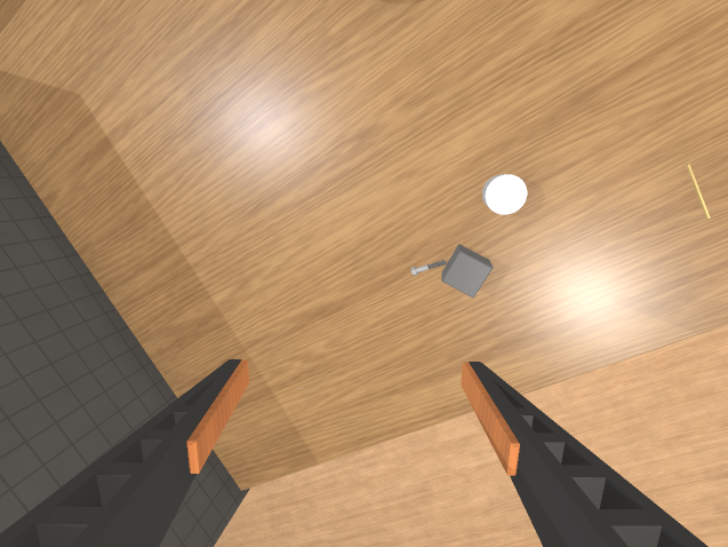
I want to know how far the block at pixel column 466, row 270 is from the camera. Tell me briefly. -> It's about 0.373 meters away.
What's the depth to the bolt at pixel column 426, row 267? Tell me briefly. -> 0.413 meters.
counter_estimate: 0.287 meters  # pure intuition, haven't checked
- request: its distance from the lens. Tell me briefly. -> The depth is 0.413 meters.
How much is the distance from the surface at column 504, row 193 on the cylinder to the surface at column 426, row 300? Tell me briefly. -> I'd say 0.149 meters.
